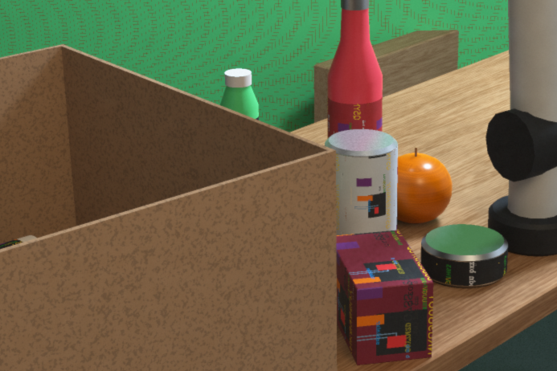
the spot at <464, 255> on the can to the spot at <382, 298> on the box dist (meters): 0.173
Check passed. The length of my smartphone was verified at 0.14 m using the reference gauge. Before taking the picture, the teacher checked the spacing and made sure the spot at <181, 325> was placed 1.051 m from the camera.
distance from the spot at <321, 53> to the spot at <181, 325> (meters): 3.048
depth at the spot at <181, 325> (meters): 1.051
